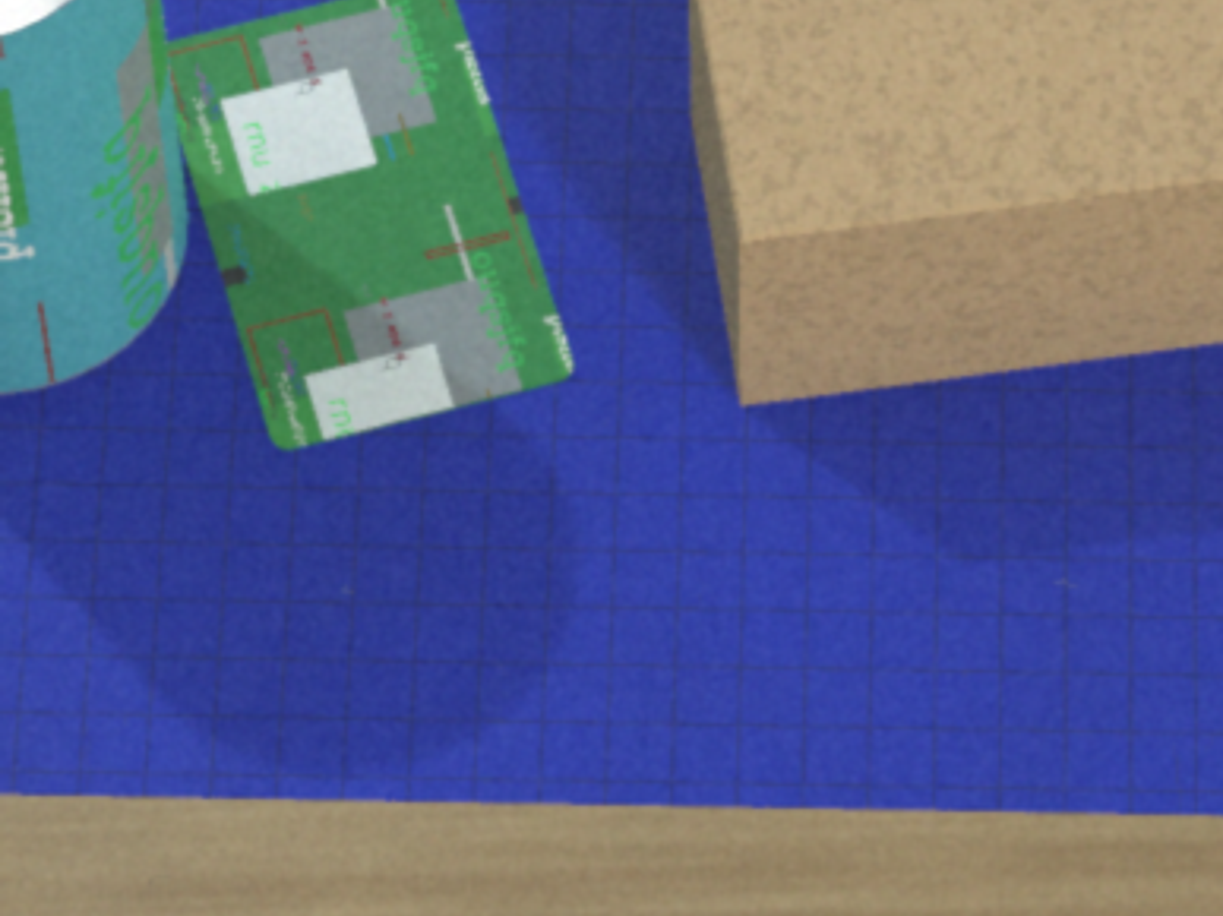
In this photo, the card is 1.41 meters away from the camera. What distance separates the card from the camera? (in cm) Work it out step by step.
Distance ≈ 141.0 cm (given)
No estimate is needed, so the answer is 141.0 cm.
